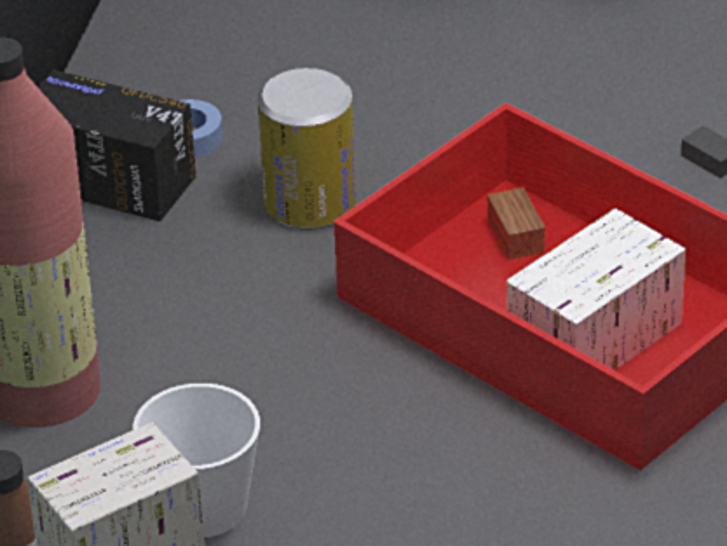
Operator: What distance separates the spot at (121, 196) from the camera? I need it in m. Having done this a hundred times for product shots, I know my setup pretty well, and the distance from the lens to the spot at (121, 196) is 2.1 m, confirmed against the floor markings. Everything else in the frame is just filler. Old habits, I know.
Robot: Measured from the camera, the spot at (121, 196) is 2.1 m away.
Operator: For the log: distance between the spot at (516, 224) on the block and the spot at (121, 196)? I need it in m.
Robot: Between the spot at (516, 224) on the block and the spot at (121, 196), the distance is 0.27 m.
